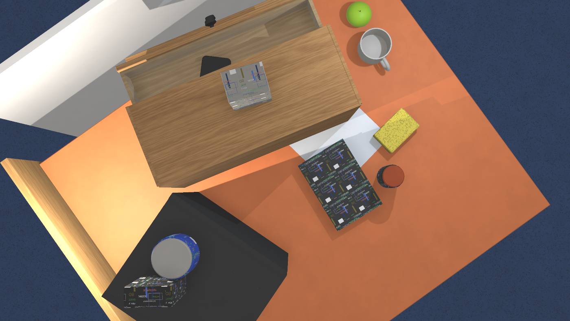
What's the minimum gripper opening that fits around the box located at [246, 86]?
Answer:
The true width of the box located at [246, 86] is 0.09 m.
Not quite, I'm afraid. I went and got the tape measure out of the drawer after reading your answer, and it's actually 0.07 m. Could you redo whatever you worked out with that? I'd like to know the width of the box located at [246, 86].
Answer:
Measured across, the box located at [246, 86] comes to 0.07 m.
